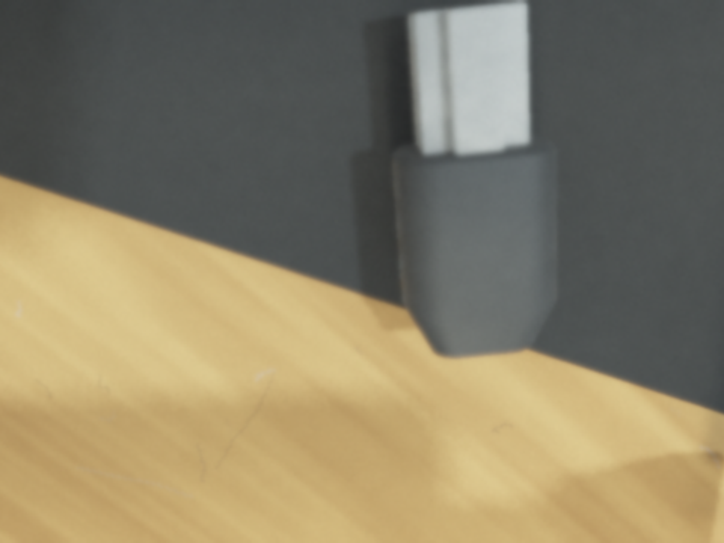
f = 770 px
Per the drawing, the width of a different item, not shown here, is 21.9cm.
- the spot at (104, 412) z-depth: 10.5cm
